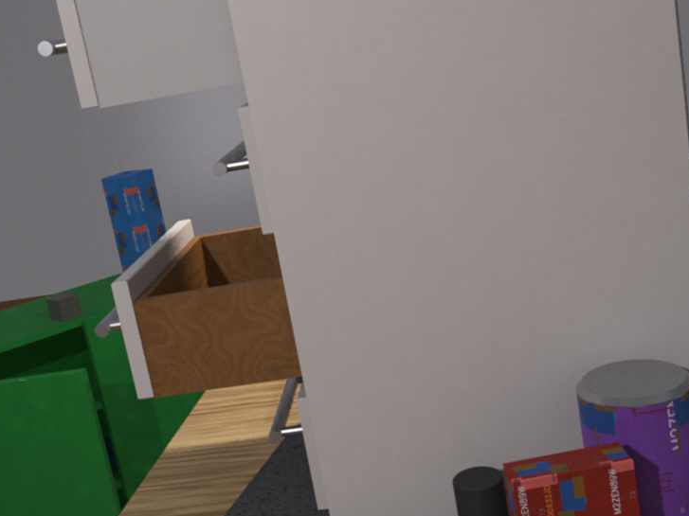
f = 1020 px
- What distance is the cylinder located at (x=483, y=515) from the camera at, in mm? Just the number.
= 673
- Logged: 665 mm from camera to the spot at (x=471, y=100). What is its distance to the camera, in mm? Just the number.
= 665
